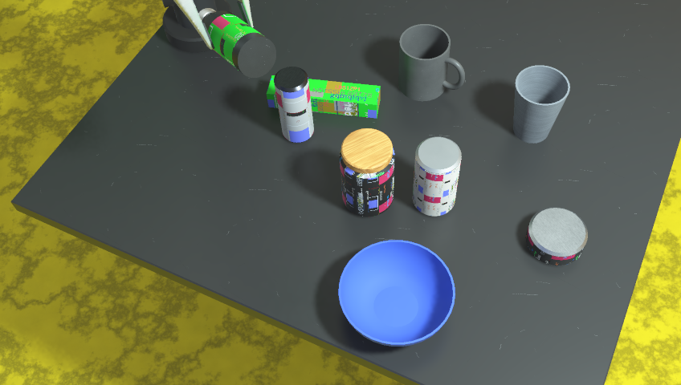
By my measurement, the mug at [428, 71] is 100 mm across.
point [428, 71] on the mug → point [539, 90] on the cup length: 192 mm
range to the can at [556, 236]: 1175 mm
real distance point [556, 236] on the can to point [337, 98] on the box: 447 mm
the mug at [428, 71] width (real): 100 mm
